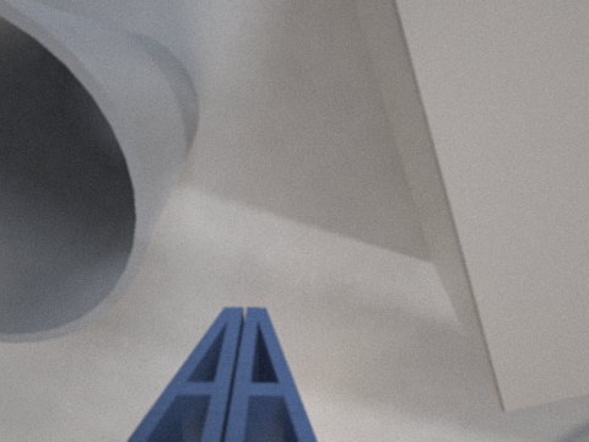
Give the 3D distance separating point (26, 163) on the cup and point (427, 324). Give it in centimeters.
approx. 19.8 cm
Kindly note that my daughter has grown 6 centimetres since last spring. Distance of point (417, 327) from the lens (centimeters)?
approx. 23.5 cm
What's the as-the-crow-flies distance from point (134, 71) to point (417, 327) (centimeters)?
approx. 18.5 cm
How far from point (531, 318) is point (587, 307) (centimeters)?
approx. 1.4 cm
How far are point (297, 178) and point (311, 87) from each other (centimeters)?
approx. 4 cm
